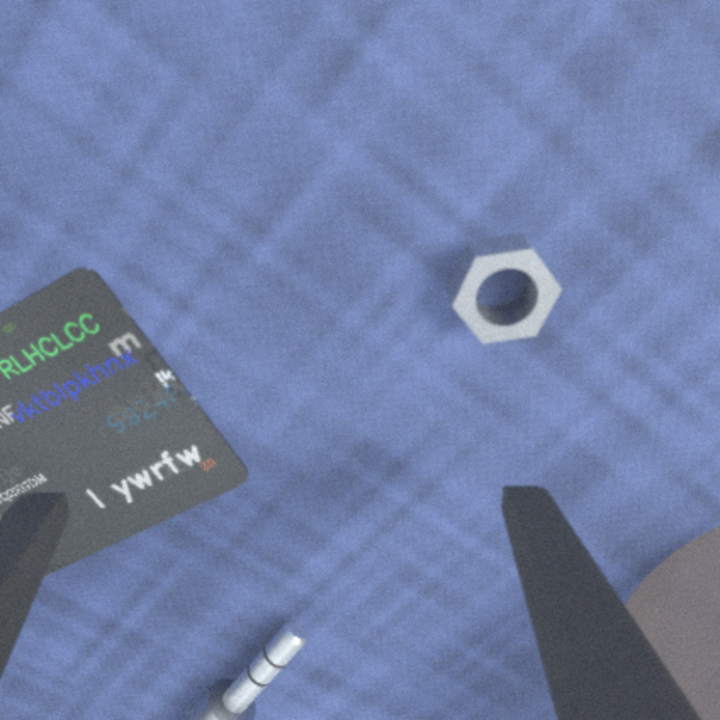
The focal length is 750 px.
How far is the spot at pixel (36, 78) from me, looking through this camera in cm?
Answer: roughly 11.8 centimeters
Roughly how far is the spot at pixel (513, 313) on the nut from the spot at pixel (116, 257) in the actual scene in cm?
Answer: roughly 7.1 centimeters
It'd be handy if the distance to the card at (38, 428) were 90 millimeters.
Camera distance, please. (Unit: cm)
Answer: roughly 14.7 centimeters
